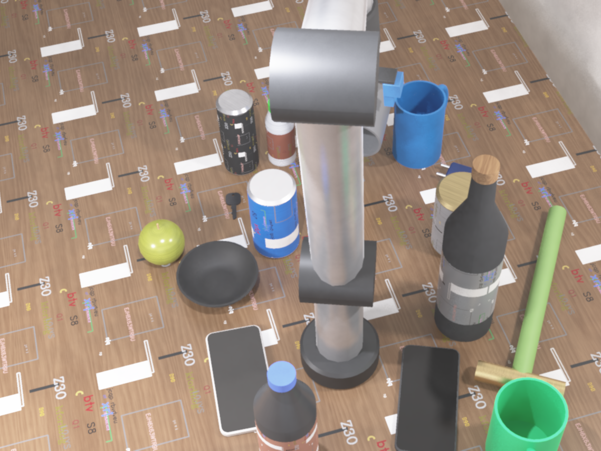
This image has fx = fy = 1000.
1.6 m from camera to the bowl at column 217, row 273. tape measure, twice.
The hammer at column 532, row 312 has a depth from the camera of 1.5 m.
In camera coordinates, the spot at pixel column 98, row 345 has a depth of 1.5 m.
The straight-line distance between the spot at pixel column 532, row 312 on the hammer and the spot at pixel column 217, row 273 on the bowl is 0.5 m.
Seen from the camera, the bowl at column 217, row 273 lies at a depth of 1.6 m.
